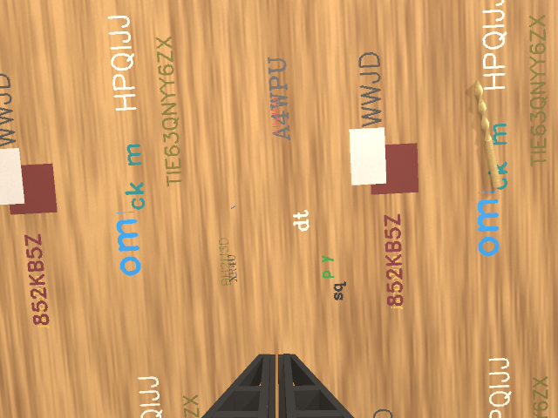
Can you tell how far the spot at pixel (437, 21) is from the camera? 179 millimetres
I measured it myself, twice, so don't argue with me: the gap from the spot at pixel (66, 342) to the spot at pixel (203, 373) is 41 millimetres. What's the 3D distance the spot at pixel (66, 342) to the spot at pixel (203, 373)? 41 millimetres
